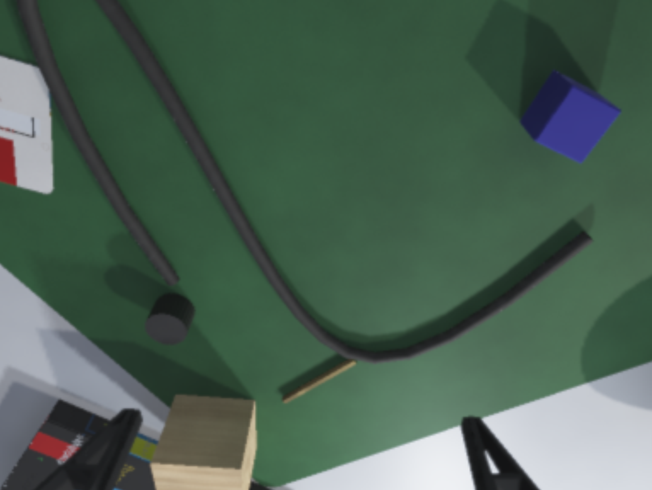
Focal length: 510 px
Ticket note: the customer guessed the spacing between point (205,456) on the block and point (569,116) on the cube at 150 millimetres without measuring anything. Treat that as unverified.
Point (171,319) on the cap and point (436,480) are 217 millimetres apart.
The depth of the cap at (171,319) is 244 millimetres.
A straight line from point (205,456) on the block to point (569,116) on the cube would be 231 millimetres long.
